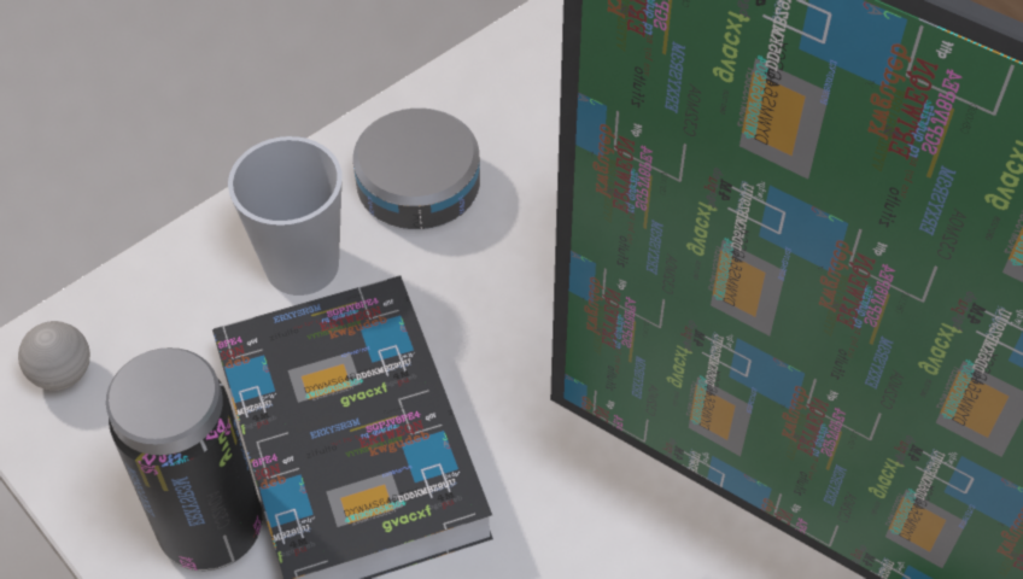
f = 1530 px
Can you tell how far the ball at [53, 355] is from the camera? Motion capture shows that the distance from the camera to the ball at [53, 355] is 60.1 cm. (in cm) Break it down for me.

Distance from the camera ≈ 60.1 cm (your figure)
So the depth is 60.1 cm.
